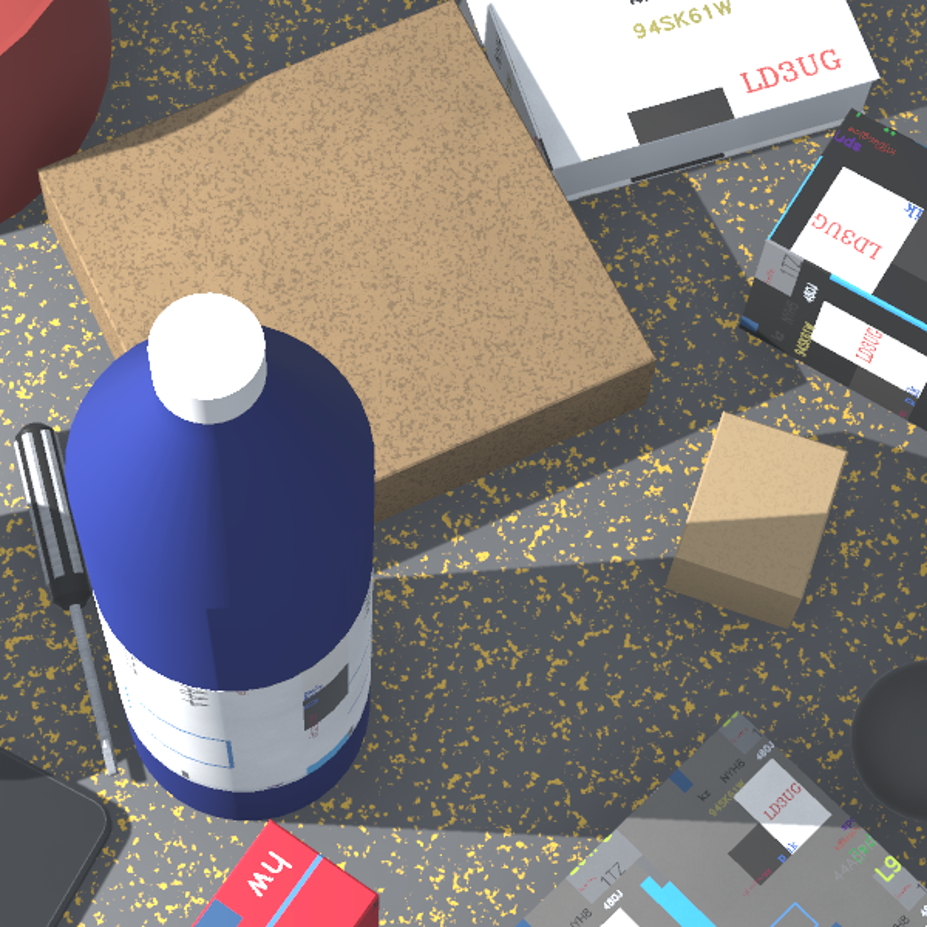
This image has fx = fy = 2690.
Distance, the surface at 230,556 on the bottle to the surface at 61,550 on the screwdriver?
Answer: 26 cm
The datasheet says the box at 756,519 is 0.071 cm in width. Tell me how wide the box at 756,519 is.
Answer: Roughly 4.7 cm. The 0.071 cm figure must have the wrong number or unit.
